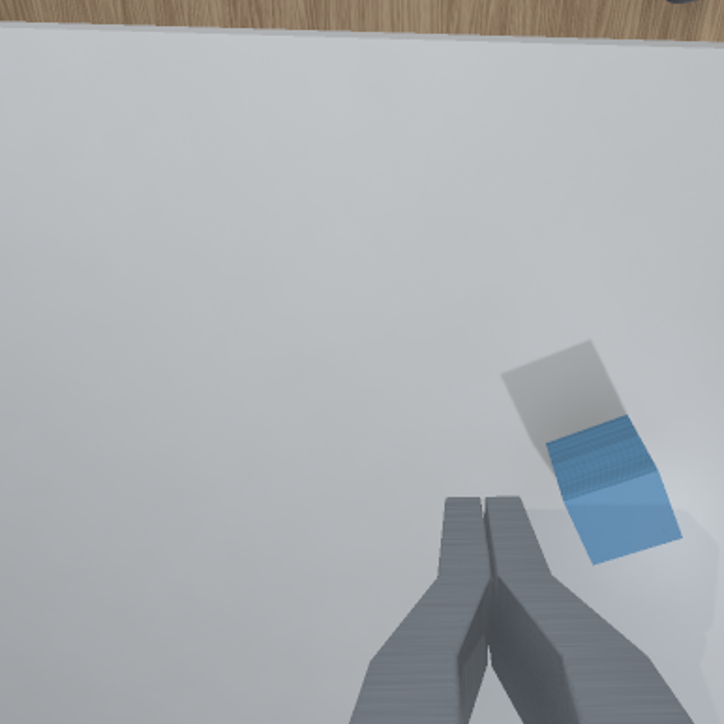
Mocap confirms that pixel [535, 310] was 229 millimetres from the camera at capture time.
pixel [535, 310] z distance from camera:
229 millimetres.
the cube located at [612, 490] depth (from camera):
221 millimetres.
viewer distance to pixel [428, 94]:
194 millimetres.
